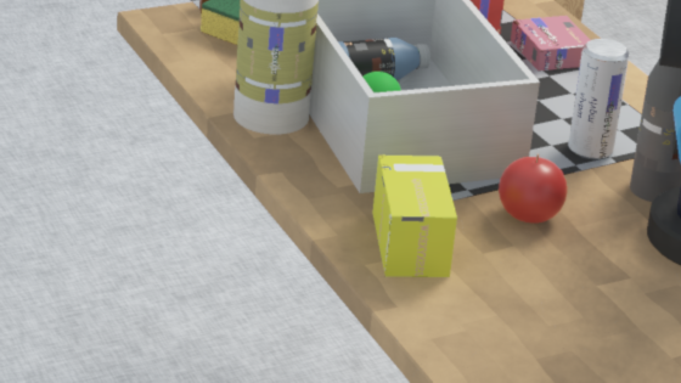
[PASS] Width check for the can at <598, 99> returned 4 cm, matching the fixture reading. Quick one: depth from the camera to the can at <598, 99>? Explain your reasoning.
Real span = 4.0 cm (from the question)
Edges: (575, 95), (621, 102)
Span in the image = √((621 - 575)² + (102 - 95)²) = 47 px
Focal length ≈ 2040 px
Depth = focal length × real span / span in the image = 2040 × 4.0 / 47 = 173.6 cm
